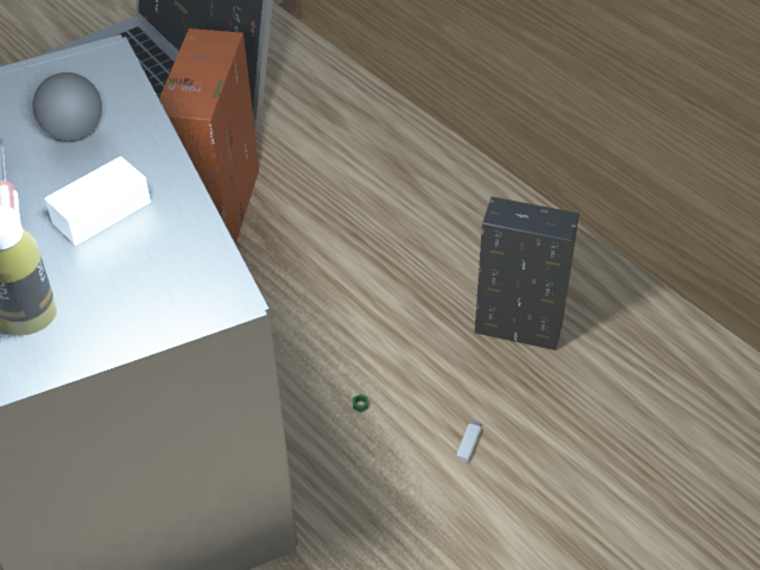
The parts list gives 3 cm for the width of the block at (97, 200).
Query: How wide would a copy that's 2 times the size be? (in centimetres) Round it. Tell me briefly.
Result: That would be 6 cm.
